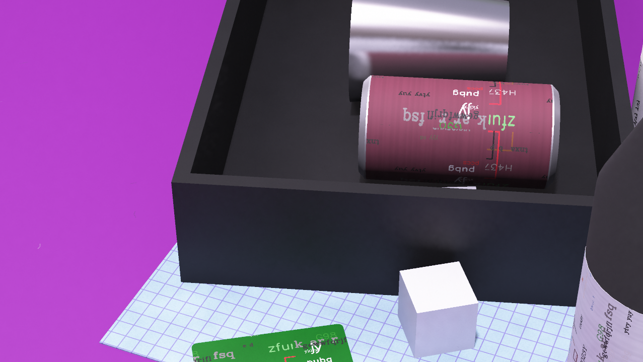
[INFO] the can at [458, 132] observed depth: 78.2 centimetres
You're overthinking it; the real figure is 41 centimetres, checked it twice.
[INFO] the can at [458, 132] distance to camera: 41 centimetres
